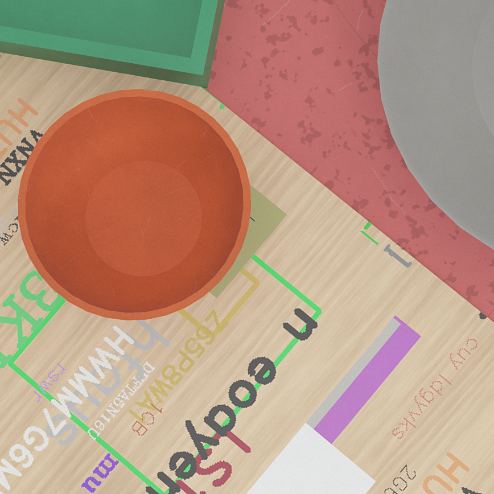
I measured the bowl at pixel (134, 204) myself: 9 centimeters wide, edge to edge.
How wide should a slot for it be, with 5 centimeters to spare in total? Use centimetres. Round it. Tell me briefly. That would be 14 centimeters.
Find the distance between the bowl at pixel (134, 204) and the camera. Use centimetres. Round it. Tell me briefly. The depth is 78 centimeters.
